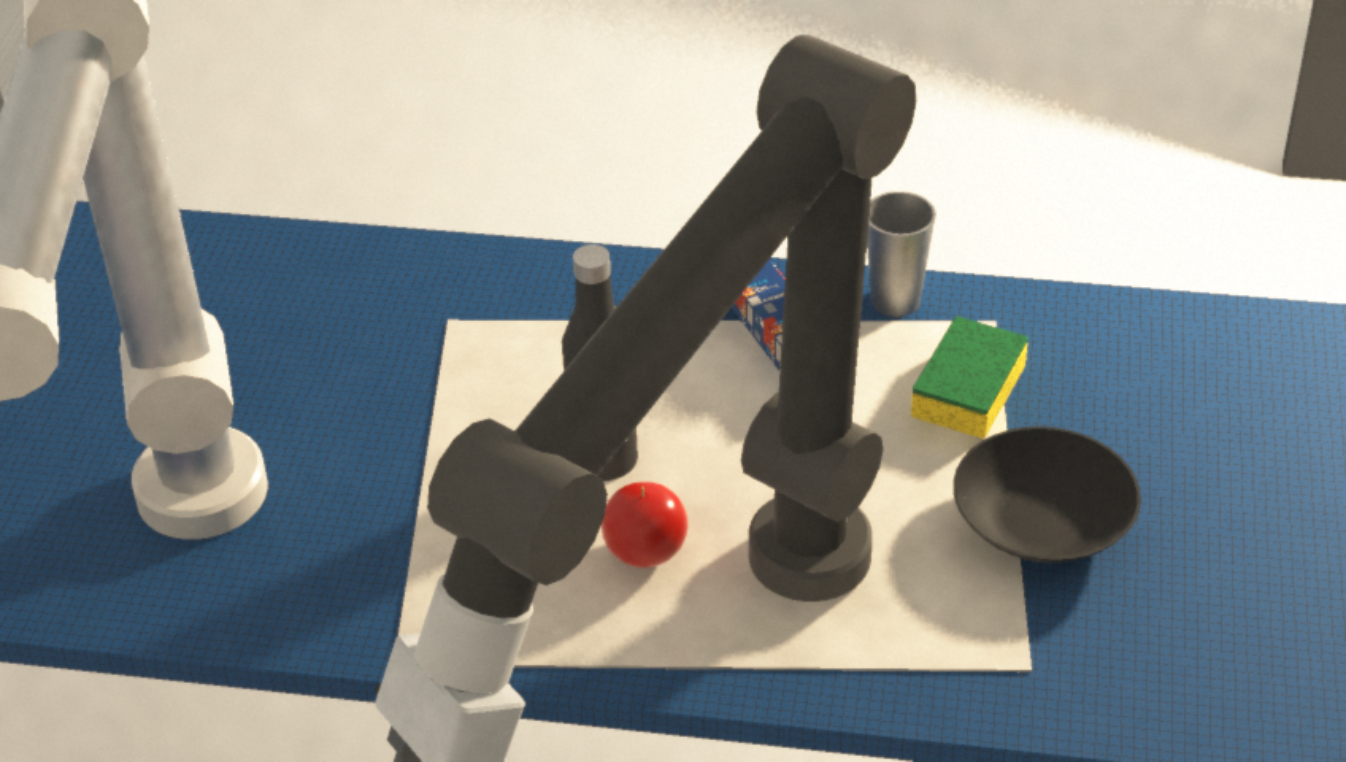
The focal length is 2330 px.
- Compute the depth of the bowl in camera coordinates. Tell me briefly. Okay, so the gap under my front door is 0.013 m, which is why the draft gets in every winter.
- Roughly 2.01 m.
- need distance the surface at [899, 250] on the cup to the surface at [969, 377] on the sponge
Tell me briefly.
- approx 0.14 m
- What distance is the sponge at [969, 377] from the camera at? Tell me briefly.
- About 2.07 m.
